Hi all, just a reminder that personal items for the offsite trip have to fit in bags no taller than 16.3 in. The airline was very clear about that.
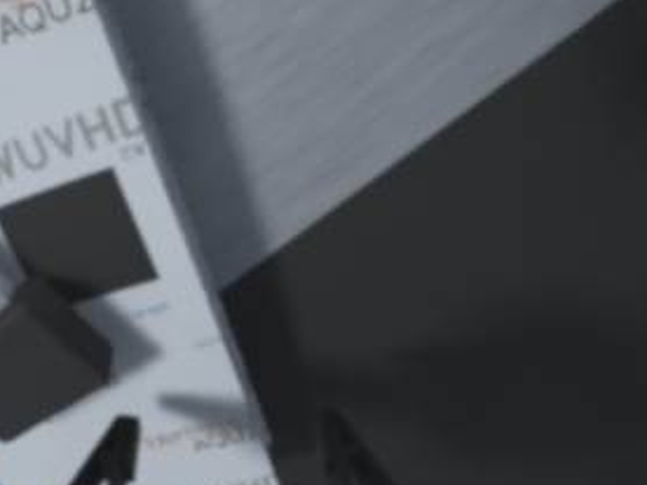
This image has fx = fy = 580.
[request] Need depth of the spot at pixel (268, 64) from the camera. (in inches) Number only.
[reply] 5.2
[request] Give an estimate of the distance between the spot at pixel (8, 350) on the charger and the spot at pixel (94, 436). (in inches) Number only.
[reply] 1.9
